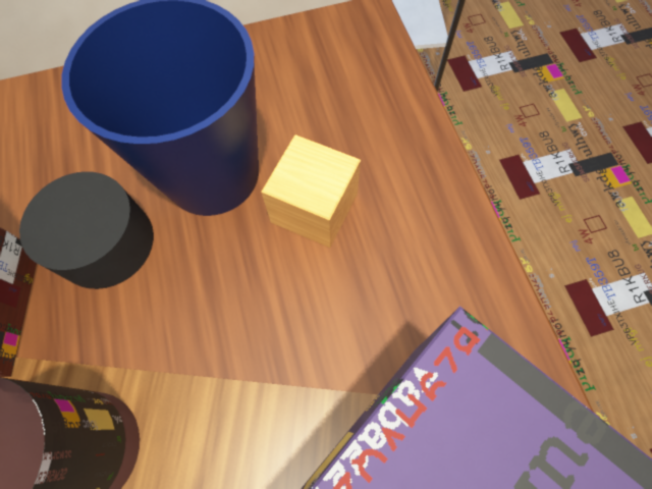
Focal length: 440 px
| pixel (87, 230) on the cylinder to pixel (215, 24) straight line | 0.112 metres |
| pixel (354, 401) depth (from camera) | 0.206 metres |
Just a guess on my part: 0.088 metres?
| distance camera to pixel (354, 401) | 0.206 metres |
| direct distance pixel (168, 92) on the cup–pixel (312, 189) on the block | 0.094 metres |
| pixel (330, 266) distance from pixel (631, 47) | 1.635 metres |
